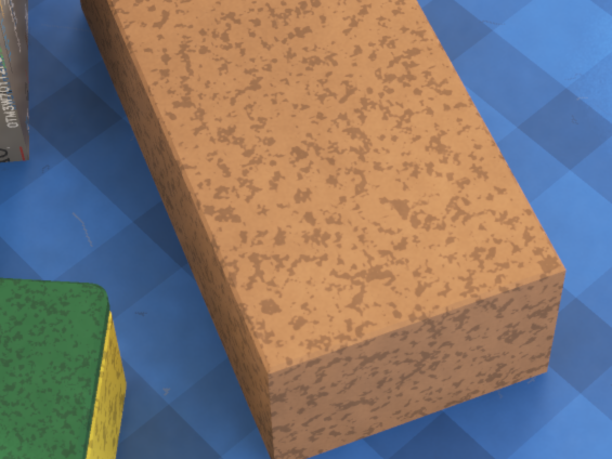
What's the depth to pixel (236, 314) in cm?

34.9

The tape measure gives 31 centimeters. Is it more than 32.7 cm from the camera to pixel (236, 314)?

no

